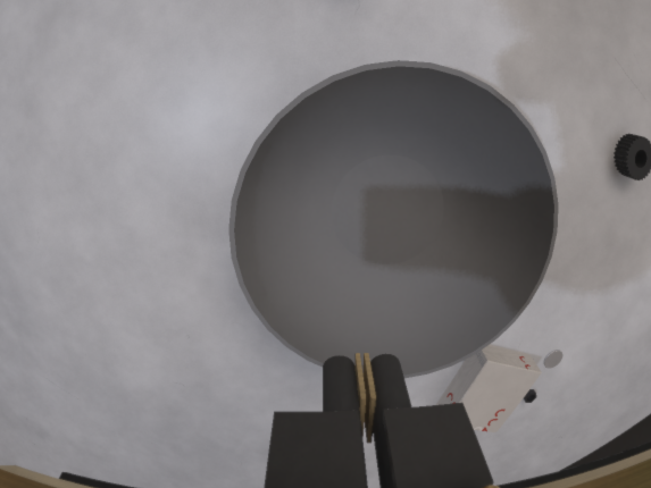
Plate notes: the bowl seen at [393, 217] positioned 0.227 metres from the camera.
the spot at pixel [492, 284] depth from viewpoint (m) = 0.214
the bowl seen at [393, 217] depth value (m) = 0.227
